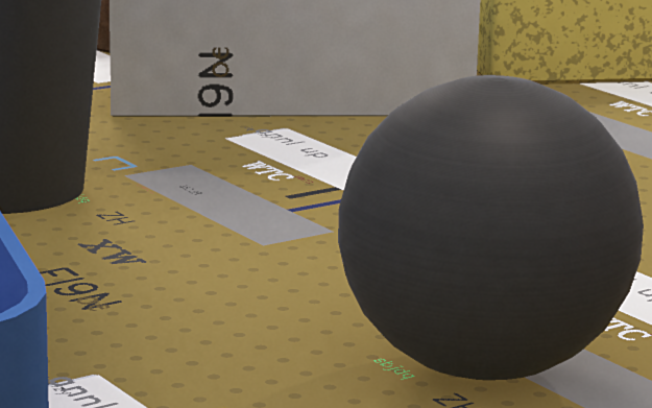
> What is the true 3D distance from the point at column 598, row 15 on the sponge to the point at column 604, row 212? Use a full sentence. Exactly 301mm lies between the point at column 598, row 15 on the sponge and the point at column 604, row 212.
Taking depth into account, the point at column 598, row 15 on the sponge and the point at column 604, row 212 are 301mm apart.
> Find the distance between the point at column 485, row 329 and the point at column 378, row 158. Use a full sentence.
Measured in 3D, the distance from the point at column 485, row 329 to the point at column 378, row 158 is 43mm.
